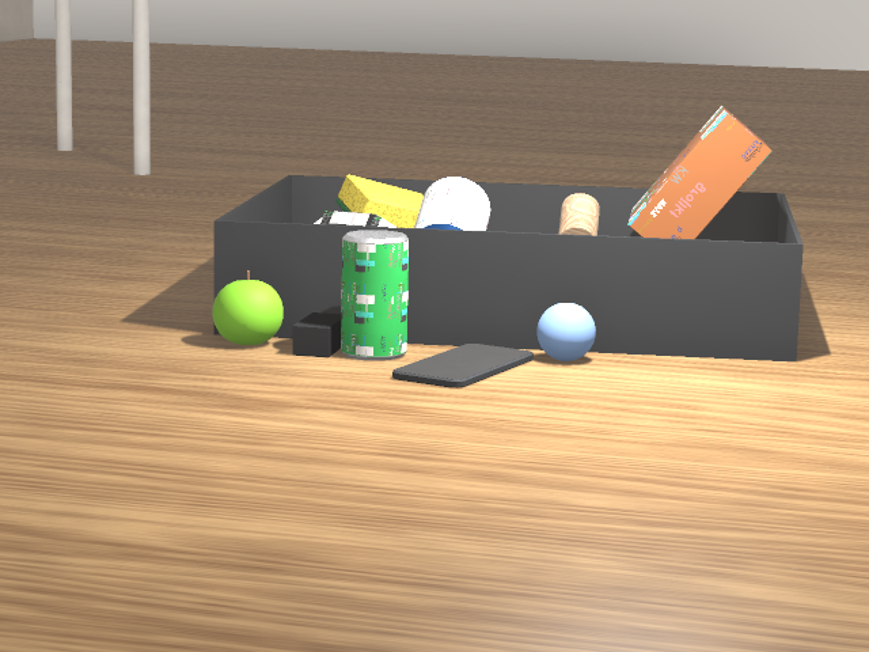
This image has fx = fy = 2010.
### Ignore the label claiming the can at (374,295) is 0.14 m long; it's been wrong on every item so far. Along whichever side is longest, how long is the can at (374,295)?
Roughly 0.13 m.

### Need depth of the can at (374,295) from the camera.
1.97 m from the camera.

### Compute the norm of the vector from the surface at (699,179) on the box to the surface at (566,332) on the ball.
I get 0.28 m.

